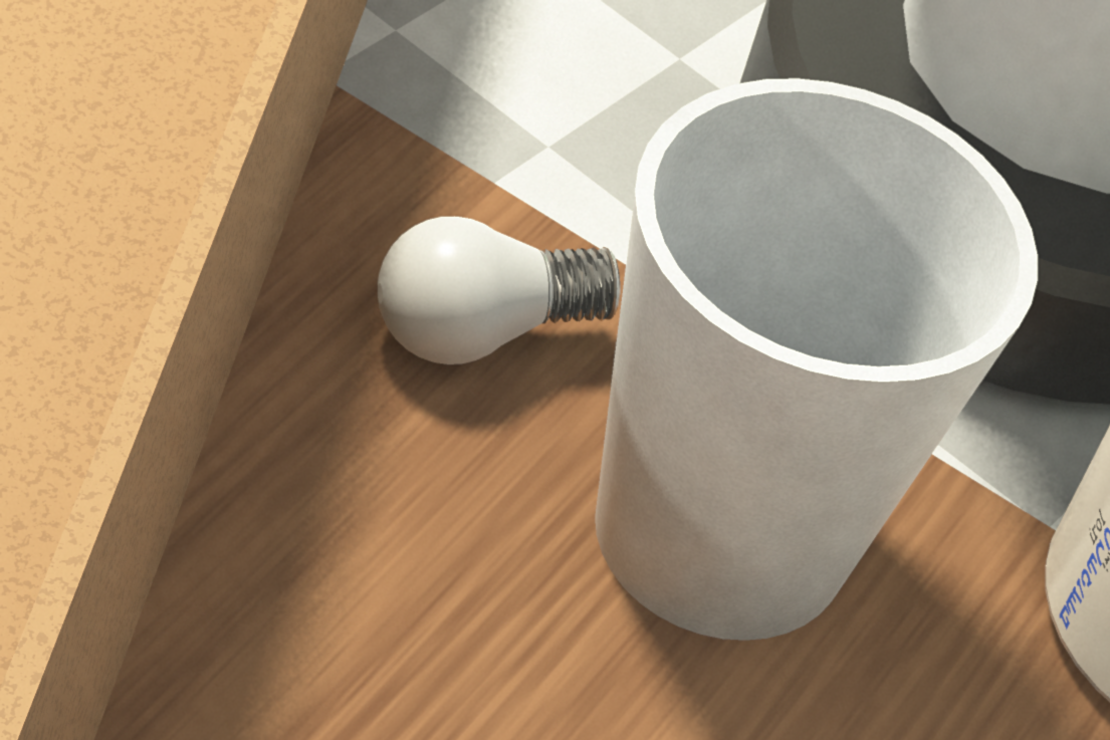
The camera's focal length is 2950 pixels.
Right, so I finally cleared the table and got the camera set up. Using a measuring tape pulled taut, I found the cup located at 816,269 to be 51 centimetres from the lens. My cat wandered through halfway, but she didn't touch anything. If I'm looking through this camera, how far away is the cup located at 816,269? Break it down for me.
Distance from the camera = 51.0 cm, as given
There's nothing to calculate: the depth is 51.0 cm.
